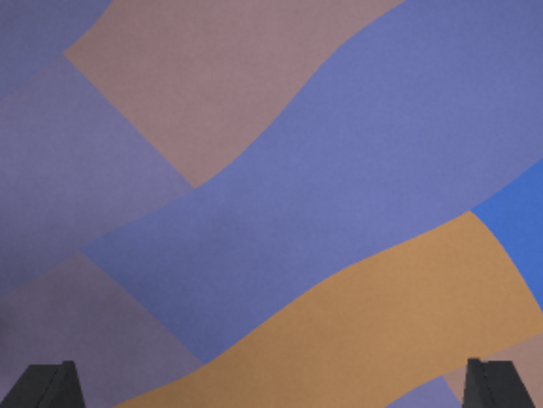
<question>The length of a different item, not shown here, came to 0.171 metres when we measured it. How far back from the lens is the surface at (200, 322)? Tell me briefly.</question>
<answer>Maybe 0.204 metres.</answer>
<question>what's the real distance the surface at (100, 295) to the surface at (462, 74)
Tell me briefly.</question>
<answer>approx 0.126 metres</answer>
